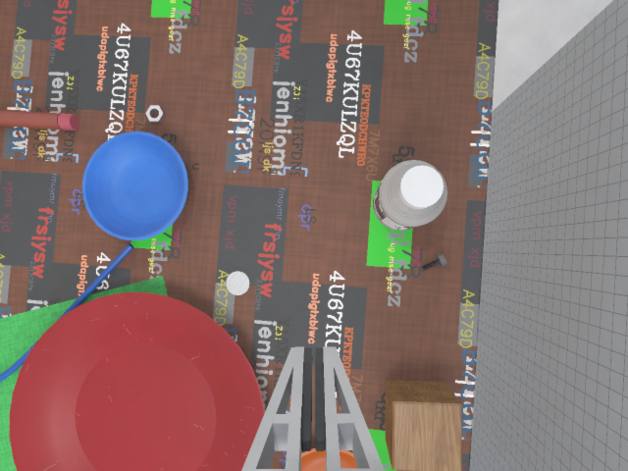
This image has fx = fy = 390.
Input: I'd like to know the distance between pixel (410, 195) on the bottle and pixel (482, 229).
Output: approx. 141 mm
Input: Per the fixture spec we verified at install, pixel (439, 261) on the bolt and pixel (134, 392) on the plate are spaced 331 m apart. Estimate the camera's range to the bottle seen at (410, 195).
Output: approx. 281 mm
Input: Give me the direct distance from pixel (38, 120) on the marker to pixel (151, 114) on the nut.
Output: approx. 115 mm
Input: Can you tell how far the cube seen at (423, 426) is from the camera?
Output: approx. 326 mm
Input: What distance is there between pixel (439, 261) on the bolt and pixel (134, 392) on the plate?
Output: Roughly 331 mm. The 331 m figure must have the wrong number or unit.
